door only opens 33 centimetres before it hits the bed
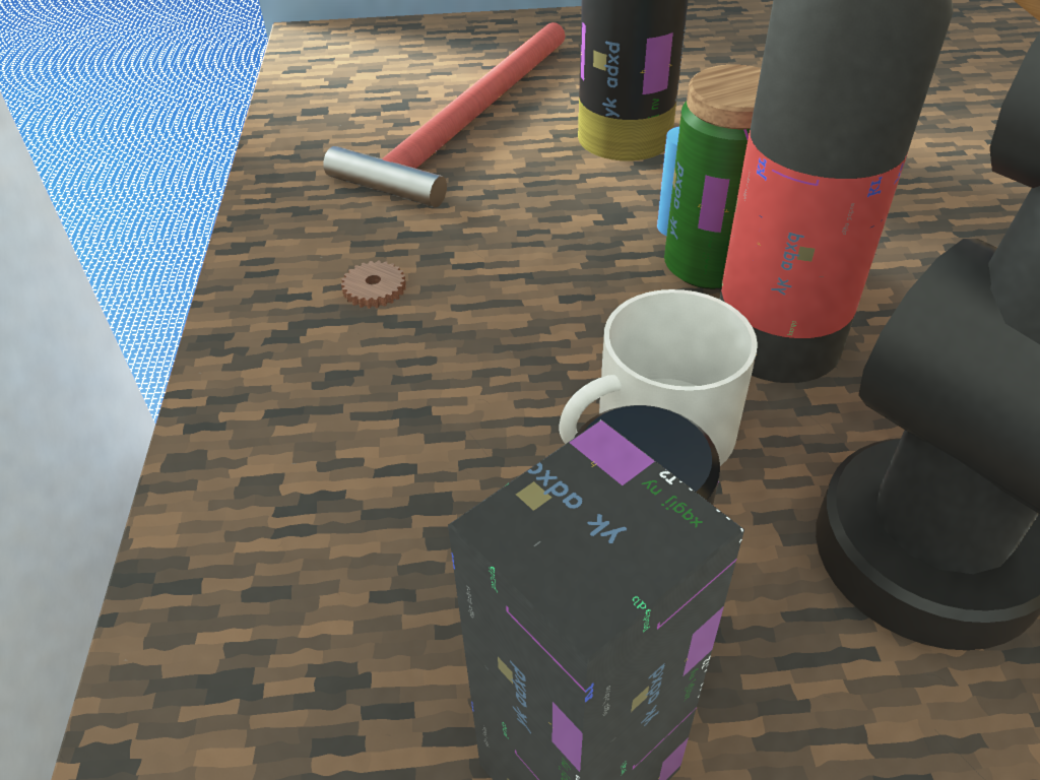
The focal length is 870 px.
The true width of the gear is 5 centimetres.
